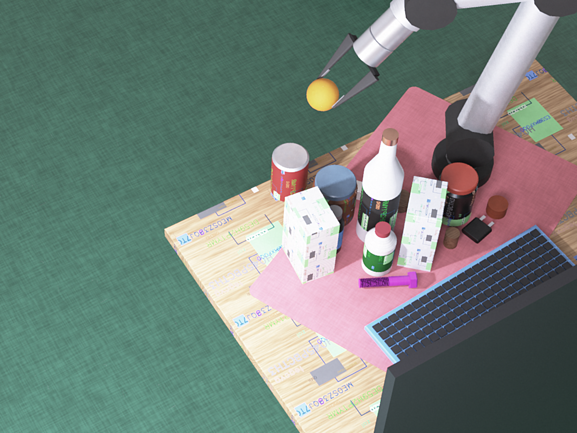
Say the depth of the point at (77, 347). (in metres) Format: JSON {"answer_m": 3.2}
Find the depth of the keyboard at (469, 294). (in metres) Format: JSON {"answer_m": 2.51}
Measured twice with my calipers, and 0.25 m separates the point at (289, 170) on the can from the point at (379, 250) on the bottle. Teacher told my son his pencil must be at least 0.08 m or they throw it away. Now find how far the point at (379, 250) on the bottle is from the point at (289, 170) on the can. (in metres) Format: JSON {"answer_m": 0.25}
